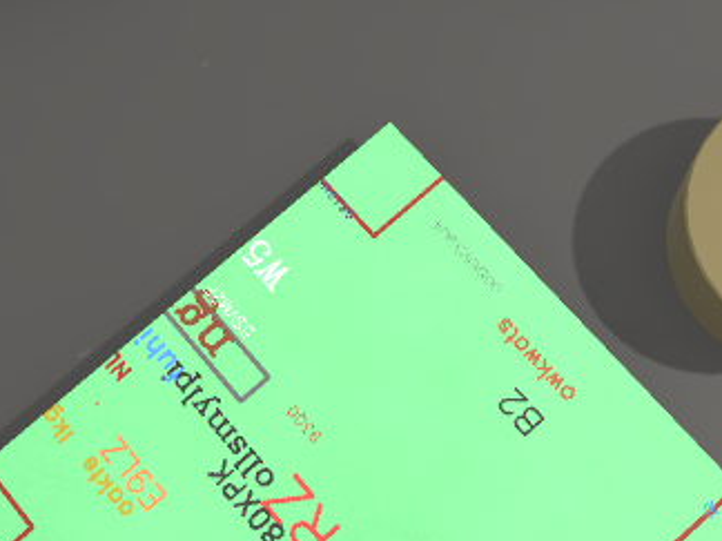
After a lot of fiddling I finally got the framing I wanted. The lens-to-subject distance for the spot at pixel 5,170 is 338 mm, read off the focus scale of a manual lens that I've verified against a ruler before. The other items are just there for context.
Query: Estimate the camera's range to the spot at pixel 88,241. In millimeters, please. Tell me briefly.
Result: The depth is 330 mm.
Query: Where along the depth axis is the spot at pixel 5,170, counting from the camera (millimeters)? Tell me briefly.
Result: The camera is 338 mm from the spot at pixel 5,170.
